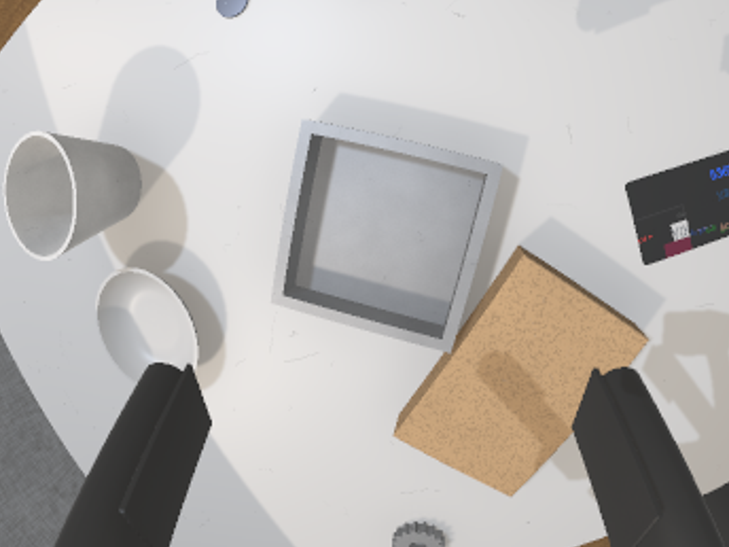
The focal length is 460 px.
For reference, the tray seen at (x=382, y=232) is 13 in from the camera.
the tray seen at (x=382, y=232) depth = 13 in
